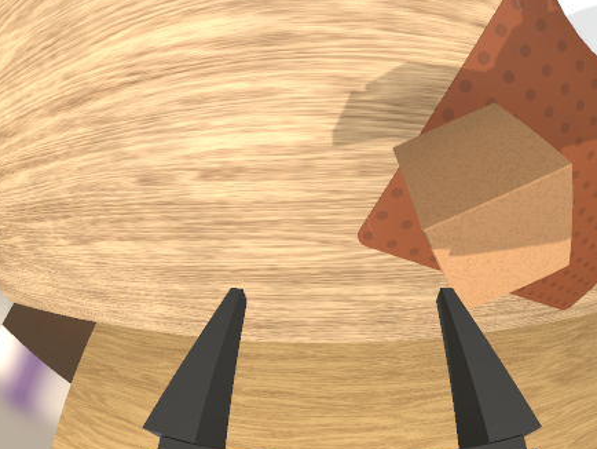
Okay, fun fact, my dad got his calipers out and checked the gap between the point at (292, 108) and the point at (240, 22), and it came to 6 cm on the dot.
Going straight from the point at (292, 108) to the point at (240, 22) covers 6 cm.
